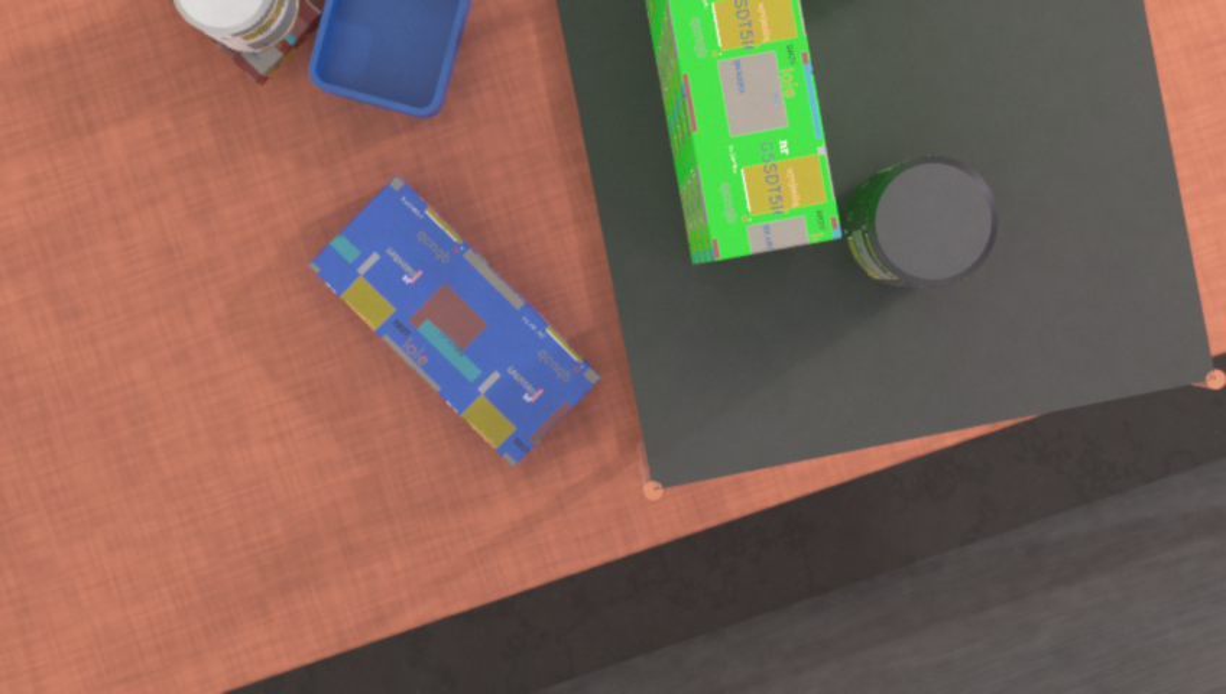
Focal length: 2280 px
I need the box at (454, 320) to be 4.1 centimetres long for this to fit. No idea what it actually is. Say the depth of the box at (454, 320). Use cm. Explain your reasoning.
Actual size ≈ 19.5 cm
Endpoints: (353, 220), (557, 421)
Apparent size = √((557 − 353)² + (421 − 220)²) = 286 px
Depth = focal length × actual size / apparent size = 2280 × 19.5 / 286 = 155.5 cm
